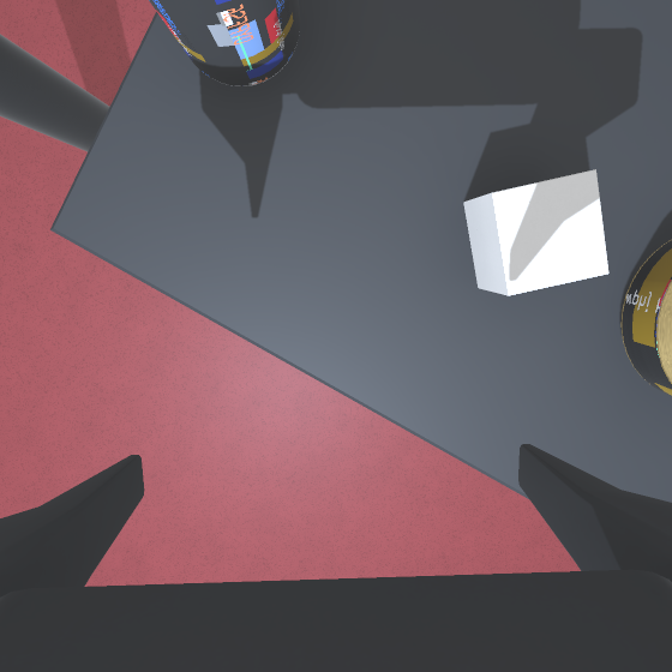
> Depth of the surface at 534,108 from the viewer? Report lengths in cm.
22.8 centimeters
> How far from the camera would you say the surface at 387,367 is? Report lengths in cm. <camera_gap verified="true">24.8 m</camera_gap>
24.8 m can't be right. It looks like about 24.8 centimeters.
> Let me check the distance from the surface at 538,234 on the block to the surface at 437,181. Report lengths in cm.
5.8 centimeters
